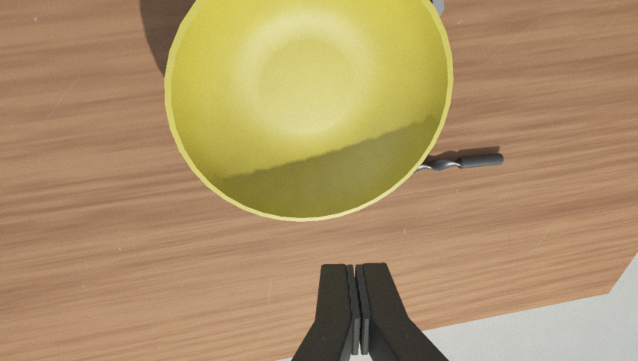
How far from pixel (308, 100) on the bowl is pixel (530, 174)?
Approximately 0.211 meters.
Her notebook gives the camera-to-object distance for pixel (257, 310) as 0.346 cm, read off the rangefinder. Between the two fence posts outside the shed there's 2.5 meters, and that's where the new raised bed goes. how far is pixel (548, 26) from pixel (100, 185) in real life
Approximately 0.319 meters.
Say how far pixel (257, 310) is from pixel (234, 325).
Approximately 0.033 meters.
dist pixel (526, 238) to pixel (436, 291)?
Approximately 0.108 meters.
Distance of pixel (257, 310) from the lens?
I think there's been a mix-up: it looks like 0.346 meters, not 0.346 cm.
